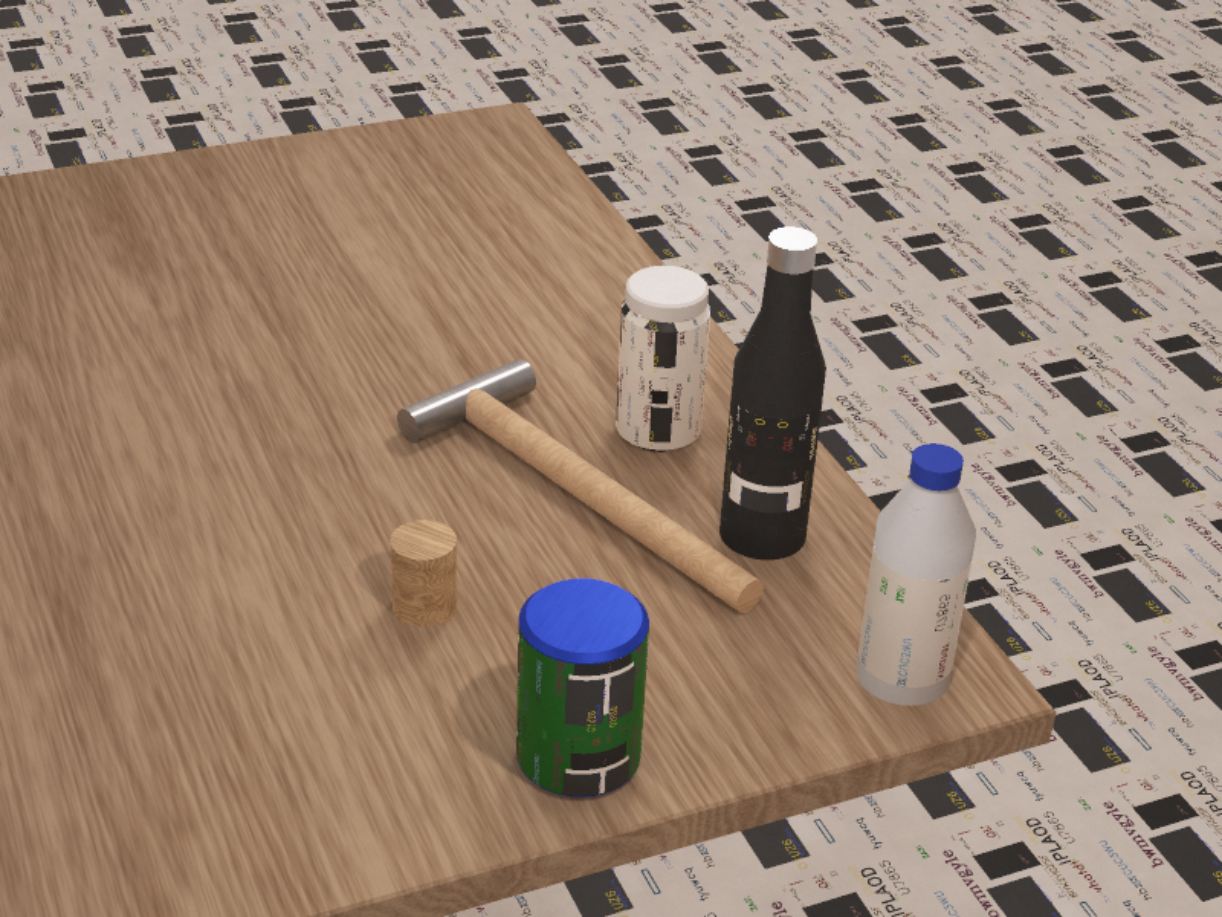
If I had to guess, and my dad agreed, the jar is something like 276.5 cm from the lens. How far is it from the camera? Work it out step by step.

Real size ≈ 6.2 cm
Endpoints: (619, 356), (706, 361)
Apparent size = √((706 − 619)² + (361 − 356)²) = 87 px
Focal length ≈ 1990 px
Depth = focal length × real size ÷ apparent size = 1990 × 6.2 ÷ 87 = 141.8 cm
